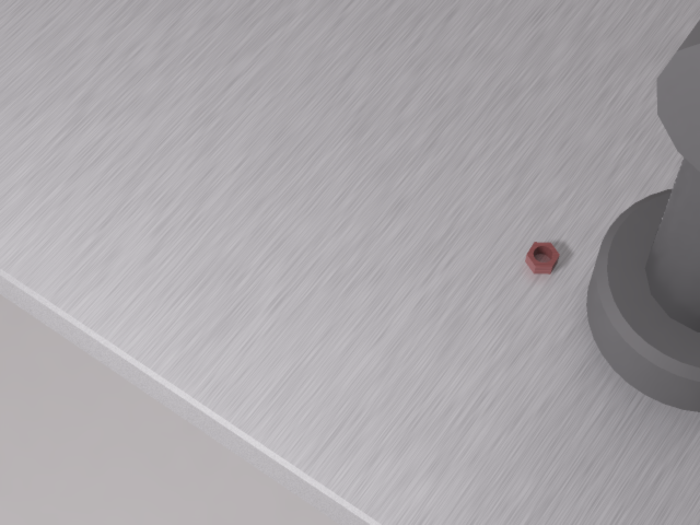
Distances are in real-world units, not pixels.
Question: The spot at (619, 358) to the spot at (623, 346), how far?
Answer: 1.1 centimeters.

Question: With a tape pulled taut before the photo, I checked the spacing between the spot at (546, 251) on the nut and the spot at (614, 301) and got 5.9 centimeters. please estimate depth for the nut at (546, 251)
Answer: 60.8 centimeters.

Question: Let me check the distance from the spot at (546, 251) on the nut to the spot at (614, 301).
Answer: 5.9 centimeters.

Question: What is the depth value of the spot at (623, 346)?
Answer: 55.5 centimeters.

